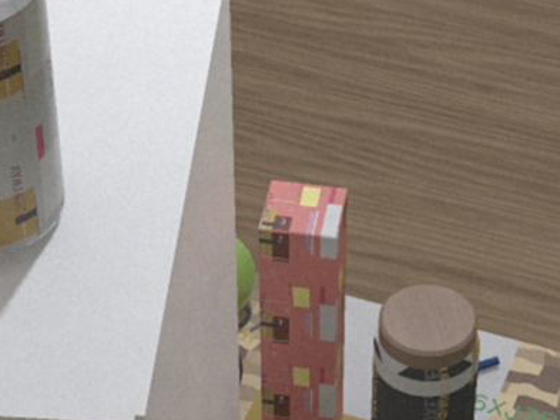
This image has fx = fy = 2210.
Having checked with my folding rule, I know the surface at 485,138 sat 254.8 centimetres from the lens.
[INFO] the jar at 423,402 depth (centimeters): 126.7
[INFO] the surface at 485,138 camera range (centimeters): 254.8
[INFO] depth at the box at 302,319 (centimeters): 129.6
